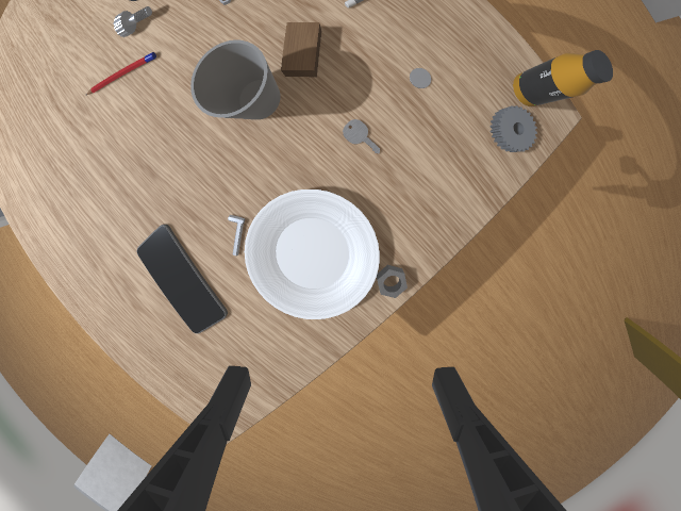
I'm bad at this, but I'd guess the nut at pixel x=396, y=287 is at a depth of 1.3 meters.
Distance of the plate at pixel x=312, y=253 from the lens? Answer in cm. 34.1cm
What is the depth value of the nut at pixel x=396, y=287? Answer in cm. 34.5cm
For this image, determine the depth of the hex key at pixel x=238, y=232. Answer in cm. 33.3cm
